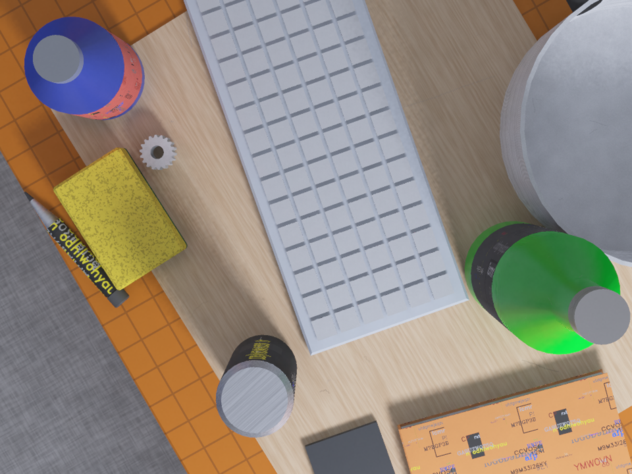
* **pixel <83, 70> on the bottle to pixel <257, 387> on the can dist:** 240mm.
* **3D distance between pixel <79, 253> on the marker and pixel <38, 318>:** 855mm.
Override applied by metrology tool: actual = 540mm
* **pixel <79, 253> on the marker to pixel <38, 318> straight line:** 540mm.
